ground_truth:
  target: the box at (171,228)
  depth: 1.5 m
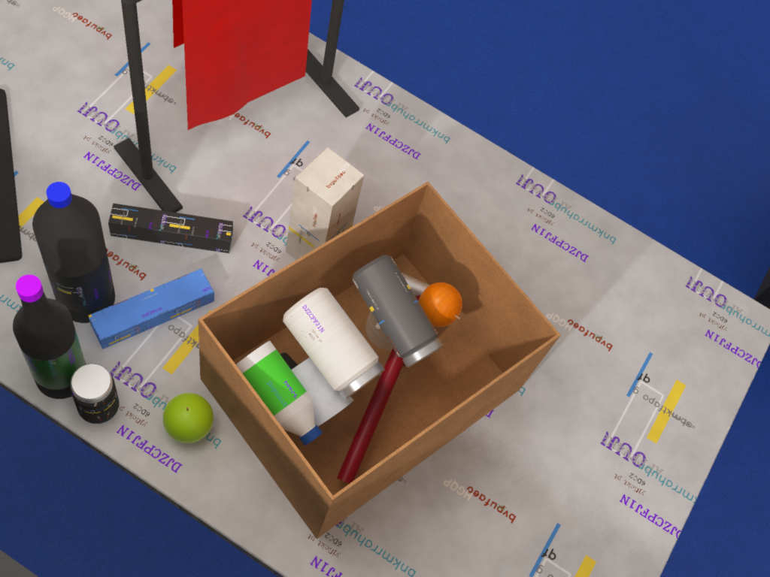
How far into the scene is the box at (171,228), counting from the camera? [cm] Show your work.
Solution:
Depth ≈ 150.0 cm (your figure)
So the depth is 150.0 cm.
